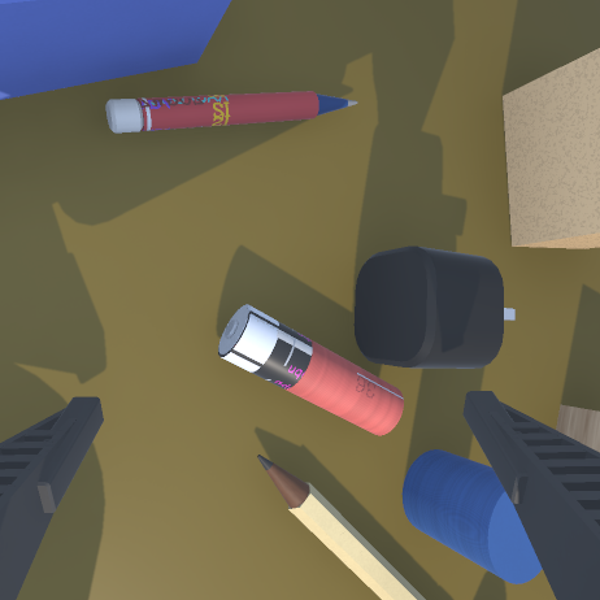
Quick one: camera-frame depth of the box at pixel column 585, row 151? roughly 18.8 cm
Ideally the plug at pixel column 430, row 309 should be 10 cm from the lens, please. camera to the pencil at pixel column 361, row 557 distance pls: roughly 16.7 cm
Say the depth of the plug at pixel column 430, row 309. roughly 14.4 cm
